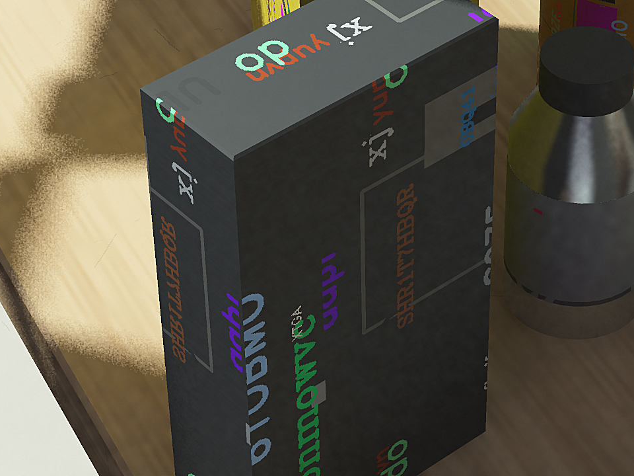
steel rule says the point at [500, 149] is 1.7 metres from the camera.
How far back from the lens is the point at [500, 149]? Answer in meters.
1.7 metres
